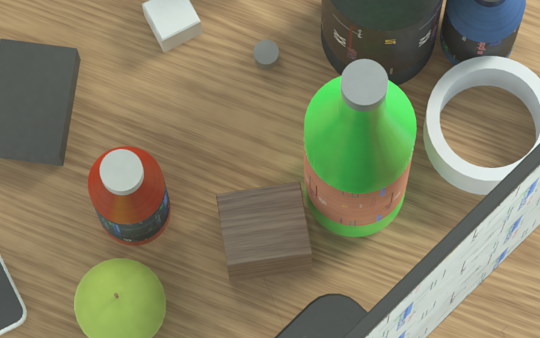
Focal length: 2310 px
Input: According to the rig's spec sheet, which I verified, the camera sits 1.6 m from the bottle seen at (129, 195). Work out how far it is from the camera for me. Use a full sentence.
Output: The z-distance from the camera to the bottle seen at (129, 195) is 1.6 m.
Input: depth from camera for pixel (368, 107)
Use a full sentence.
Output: The distance from the camera to pixel (368, 107) is 1.43 m.
